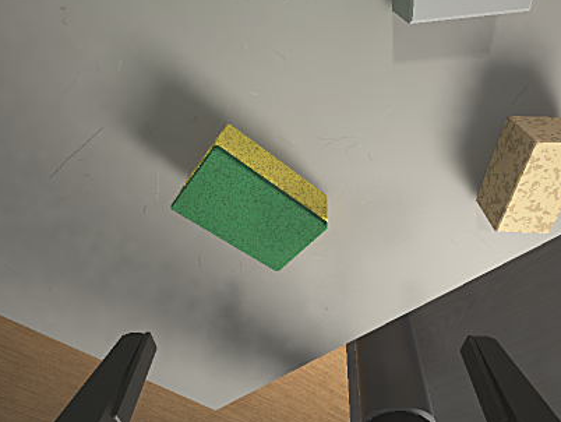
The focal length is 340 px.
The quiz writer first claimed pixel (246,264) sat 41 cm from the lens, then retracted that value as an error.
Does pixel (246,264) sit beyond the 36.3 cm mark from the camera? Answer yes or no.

No.

